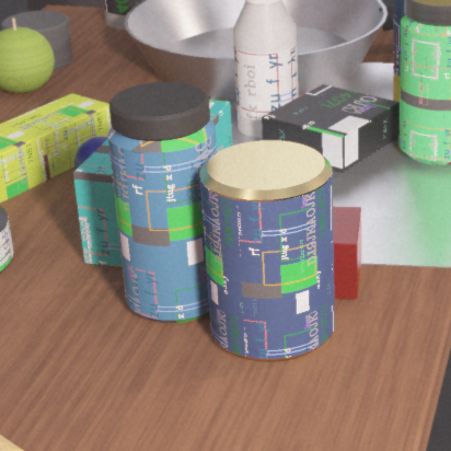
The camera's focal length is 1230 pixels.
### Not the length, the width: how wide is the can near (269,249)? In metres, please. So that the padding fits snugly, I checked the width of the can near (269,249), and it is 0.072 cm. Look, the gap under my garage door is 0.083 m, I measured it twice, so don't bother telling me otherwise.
It looks closer to 0.072 m, so I'd double-check that 0.072 cm.

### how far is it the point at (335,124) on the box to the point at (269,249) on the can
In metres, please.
About 0.286 m.

